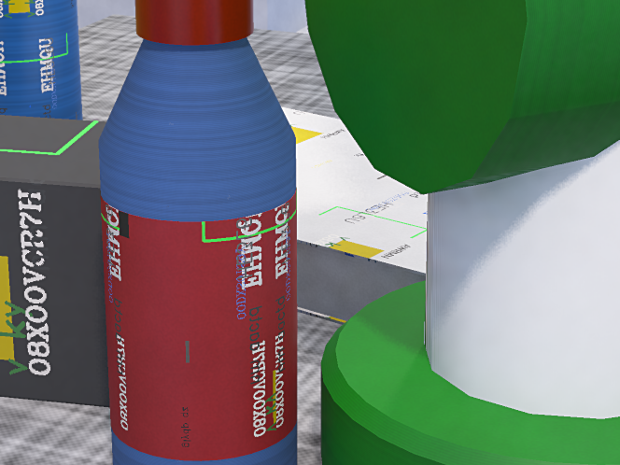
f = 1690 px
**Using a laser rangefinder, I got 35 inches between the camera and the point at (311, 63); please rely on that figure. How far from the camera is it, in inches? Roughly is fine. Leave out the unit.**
35

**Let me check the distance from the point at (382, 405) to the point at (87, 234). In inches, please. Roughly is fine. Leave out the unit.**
4

